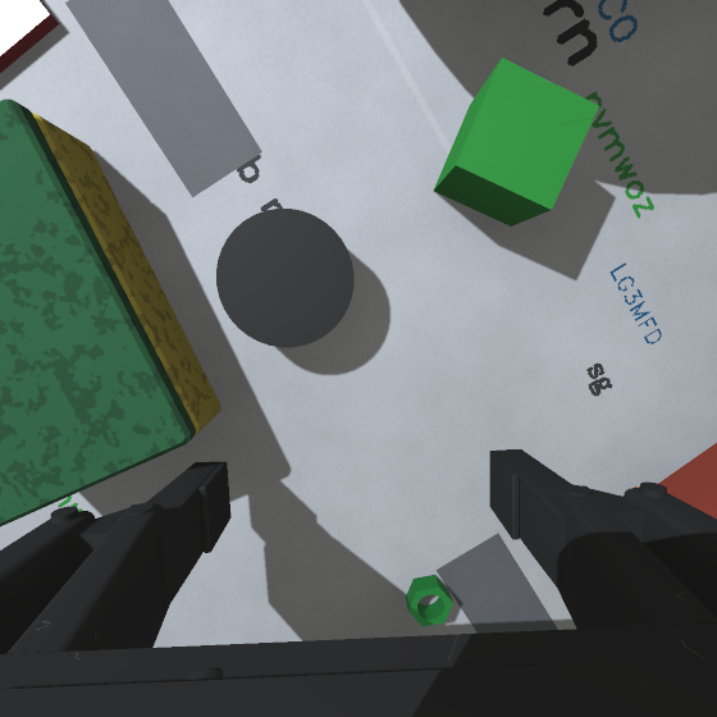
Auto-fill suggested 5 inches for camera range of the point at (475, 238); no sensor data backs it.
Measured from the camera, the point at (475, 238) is 5.3 inches away.
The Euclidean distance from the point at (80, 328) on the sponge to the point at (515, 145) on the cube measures 4.4 inches.
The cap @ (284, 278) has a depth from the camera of 4.6 inches.
